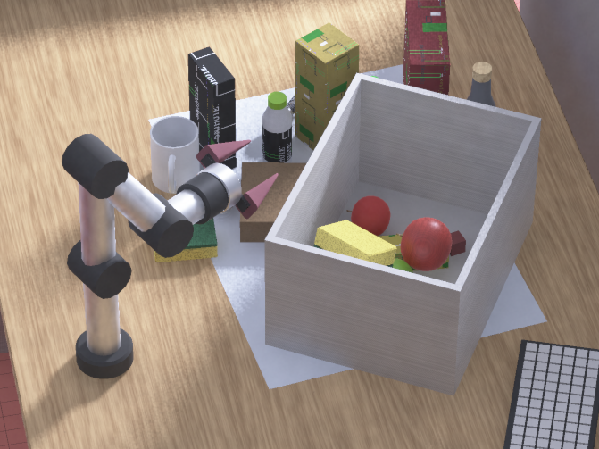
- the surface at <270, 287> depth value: 4.18 m
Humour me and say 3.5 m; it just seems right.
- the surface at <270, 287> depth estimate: 4.18 m
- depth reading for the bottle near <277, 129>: 4.48 m
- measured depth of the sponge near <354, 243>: 4.16 m
